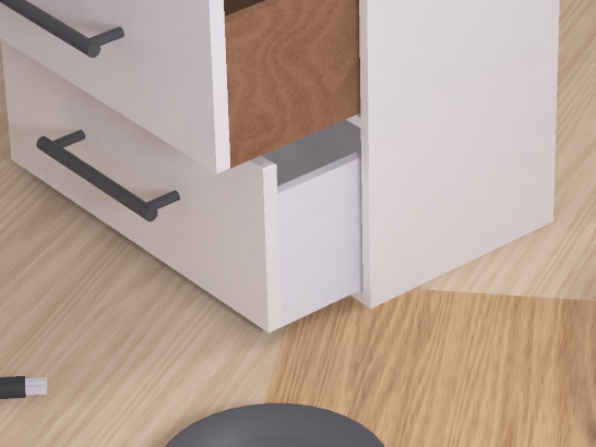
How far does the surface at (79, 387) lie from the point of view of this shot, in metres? 1.99
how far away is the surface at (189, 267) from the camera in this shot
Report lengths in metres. 2.08
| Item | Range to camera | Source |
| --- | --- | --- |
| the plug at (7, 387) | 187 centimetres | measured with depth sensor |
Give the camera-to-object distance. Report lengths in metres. 1.87
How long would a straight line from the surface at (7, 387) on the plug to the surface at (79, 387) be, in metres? 0.05
